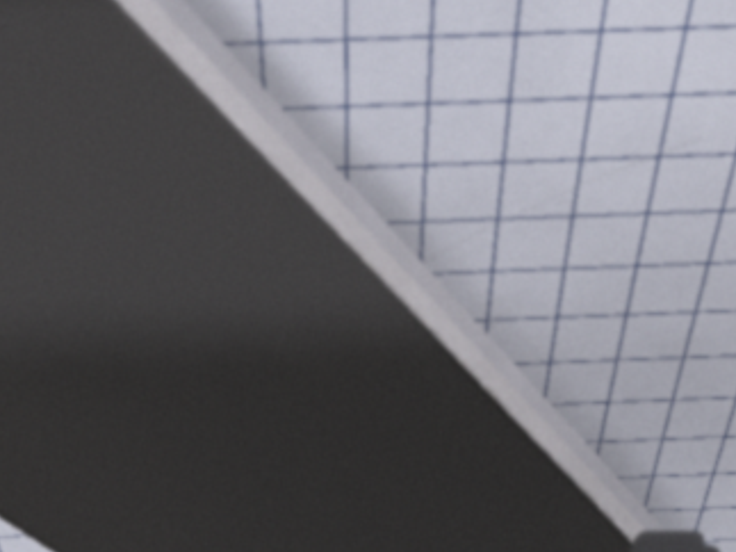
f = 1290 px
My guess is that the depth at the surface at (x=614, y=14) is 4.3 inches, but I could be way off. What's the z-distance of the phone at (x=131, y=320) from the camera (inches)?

approx. 5.8 inches

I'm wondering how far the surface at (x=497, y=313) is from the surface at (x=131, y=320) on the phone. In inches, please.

approx. 1.8 inches

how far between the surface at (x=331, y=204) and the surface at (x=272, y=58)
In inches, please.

approx. 0.7 inches

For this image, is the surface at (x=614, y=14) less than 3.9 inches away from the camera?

no

